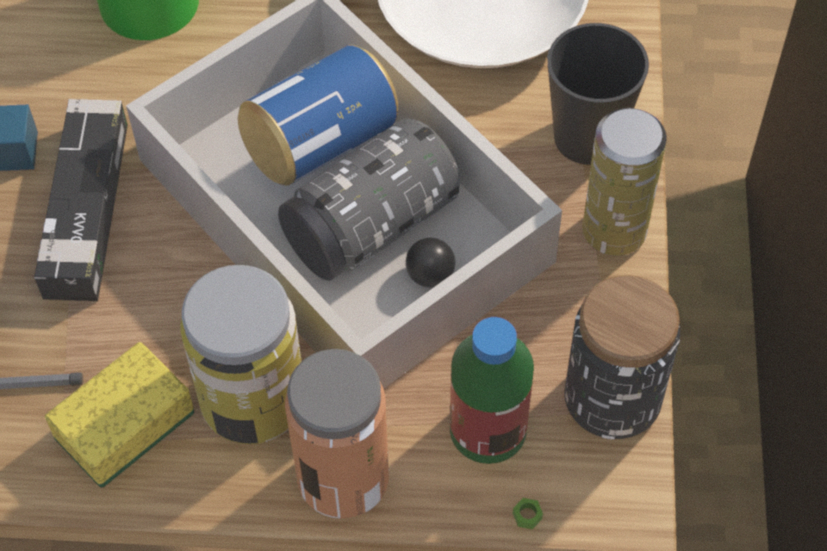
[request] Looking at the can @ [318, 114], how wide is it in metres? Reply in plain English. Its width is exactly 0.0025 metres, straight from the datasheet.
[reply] It looks closer to 0.07 metres, so I'd double-check that 0.0025 metres.
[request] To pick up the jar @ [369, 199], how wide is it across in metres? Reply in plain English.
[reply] Looks like 0.08 metres.
